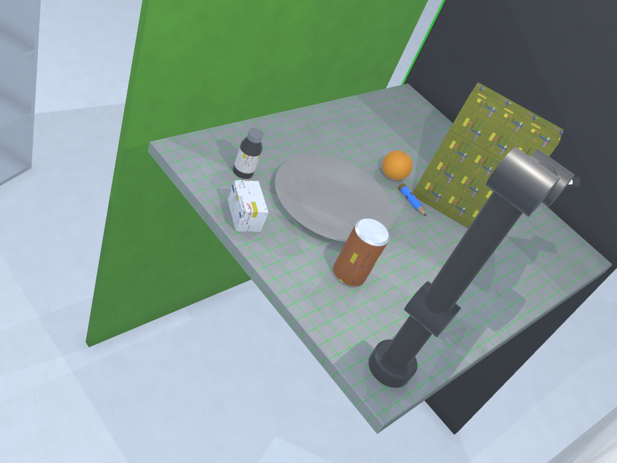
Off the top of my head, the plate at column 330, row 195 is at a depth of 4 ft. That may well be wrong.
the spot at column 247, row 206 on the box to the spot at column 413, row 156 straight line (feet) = 2
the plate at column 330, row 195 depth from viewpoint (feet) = 5
